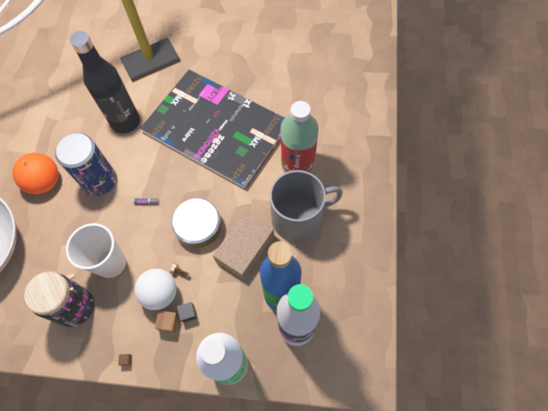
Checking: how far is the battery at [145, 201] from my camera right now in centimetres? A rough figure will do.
88 centimetres
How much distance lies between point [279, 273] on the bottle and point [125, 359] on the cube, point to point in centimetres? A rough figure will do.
32 centimetres
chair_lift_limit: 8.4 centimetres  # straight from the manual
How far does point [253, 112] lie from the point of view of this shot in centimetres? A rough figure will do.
94 centimetres
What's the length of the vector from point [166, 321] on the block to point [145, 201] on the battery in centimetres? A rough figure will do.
23 centimetres
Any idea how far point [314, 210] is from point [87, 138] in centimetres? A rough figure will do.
41 centimetres
